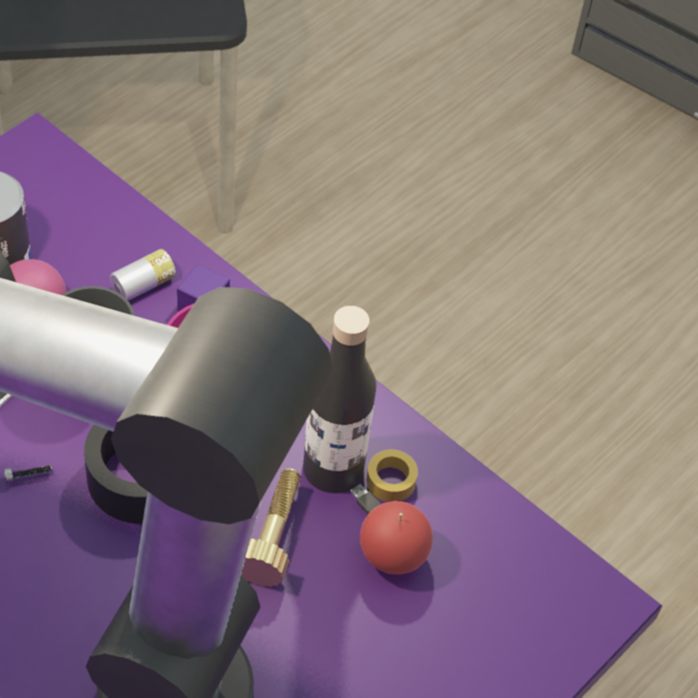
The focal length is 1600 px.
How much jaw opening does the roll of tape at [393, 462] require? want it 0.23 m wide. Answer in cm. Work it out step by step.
Distance: about 153.1 cm
Opposite edges: (367, 475), (416, 475)
Span in the image = 416 - 367 = 49 px
True span = distance * span in the image / focal length = 153.1 * 49 / 1600 = 4.7 cm
